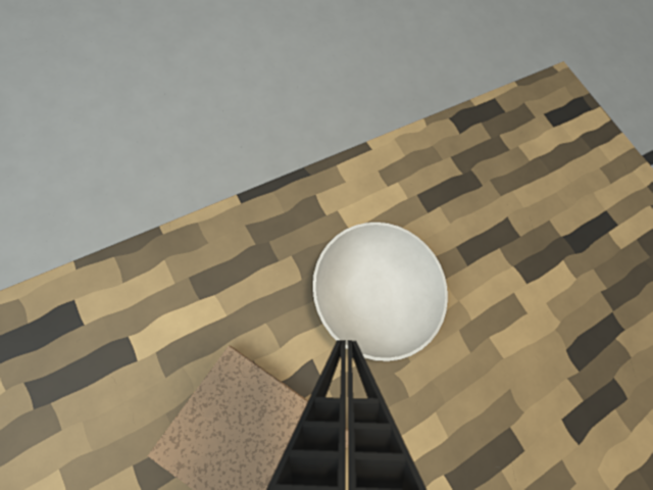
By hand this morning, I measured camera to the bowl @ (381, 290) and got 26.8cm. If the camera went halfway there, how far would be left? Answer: Going by the figure you gave, it's 13.4cm.
